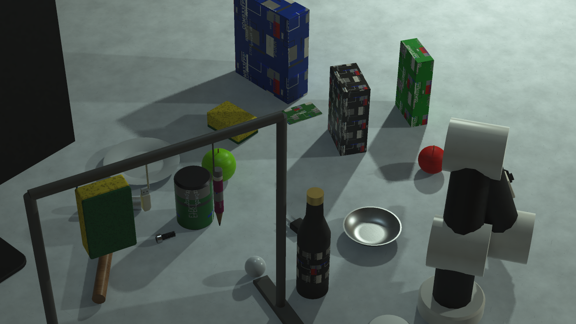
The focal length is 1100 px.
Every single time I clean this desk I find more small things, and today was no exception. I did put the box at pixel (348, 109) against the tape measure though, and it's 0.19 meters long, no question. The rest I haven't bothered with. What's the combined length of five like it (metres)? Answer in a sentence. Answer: That would be 0.95 meters.
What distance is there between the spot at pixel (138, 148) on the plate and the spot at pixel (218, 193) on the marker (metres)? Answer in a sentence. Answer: I get 0.64 meters.
